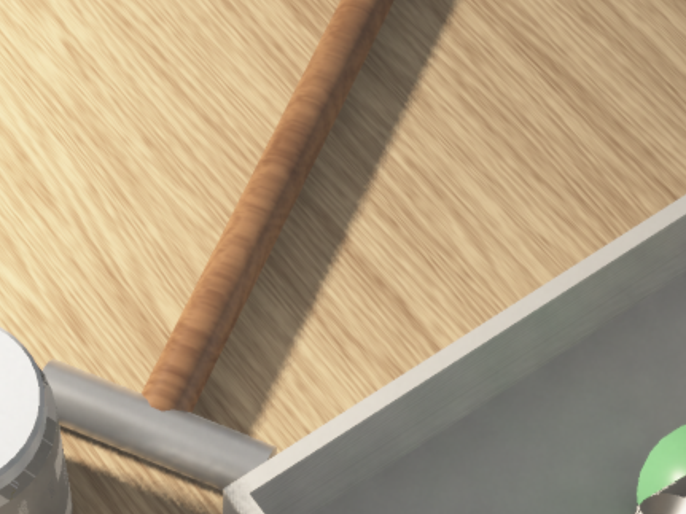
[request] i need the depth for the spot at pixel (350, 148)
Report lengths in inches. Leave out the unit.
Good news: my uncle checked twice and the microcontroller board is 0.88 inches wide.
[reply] 39.5
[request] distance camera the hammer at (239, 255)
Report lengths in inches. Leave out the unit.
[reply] 37
